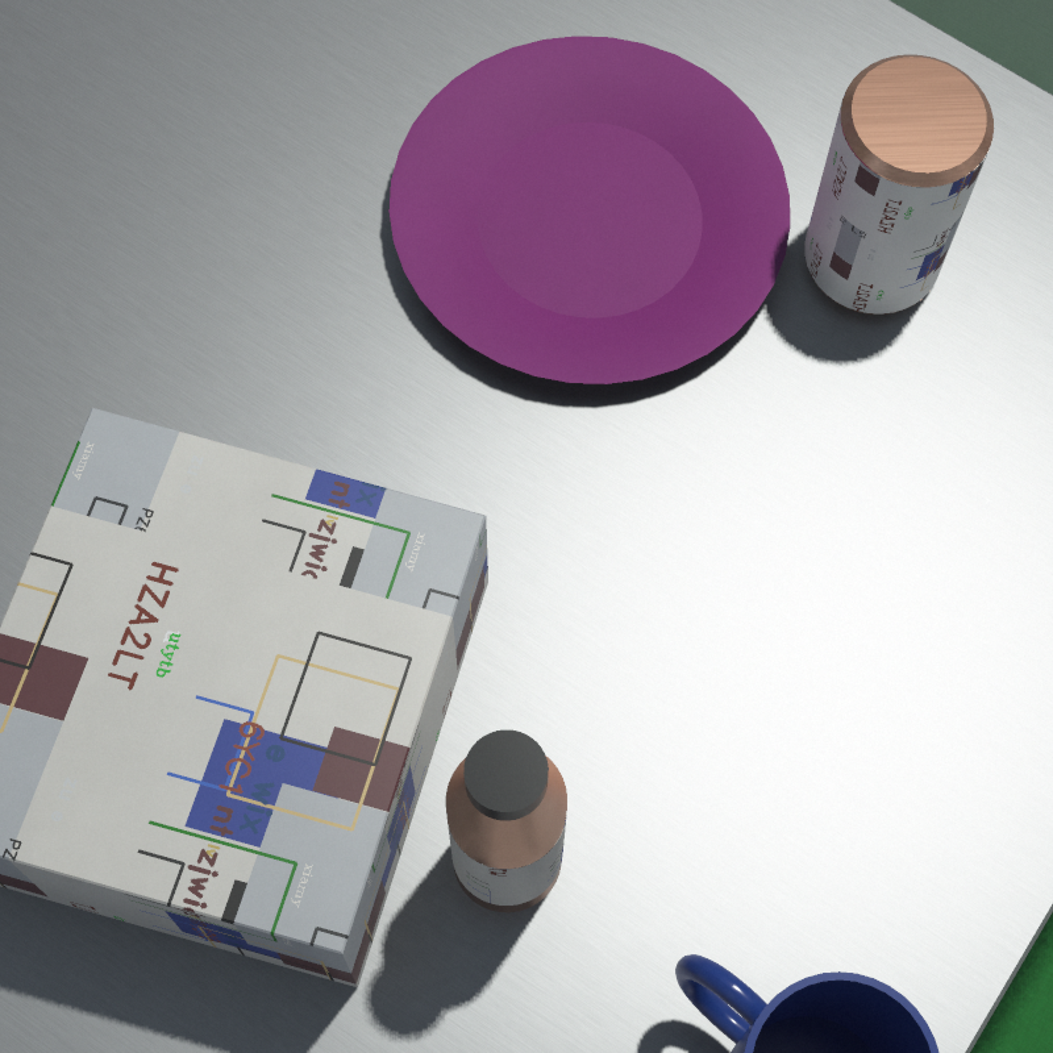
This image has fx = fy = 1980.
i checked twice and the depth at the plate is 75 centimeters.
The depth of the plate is 75 centimeters.
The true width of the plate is 15 centimeters.
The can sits 66 centimeters from the camera.
